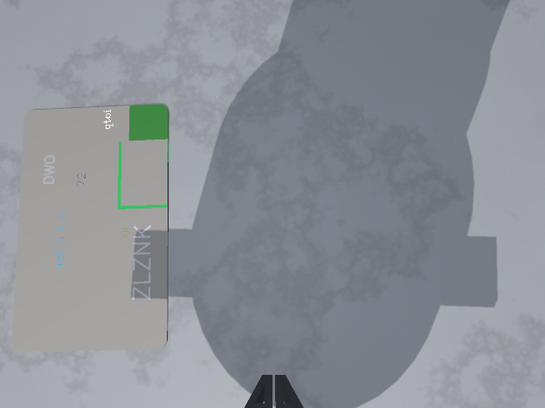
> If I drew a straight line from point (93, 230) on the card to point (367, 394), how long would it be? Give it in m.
It comes to 0.108 metres.
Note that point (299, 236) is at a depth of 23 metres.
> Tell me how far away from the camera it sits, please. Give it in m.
About 0.114 metres, going by the photo. Is 23 metres a typo?
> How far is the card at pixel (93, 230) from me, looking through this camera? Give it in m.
Its depth is about 0.117 metres.
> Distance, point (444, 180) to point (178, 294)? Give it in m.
It's about 0.1 metres.
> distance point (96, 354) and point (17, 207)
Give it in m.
Close to 0.06 metres.
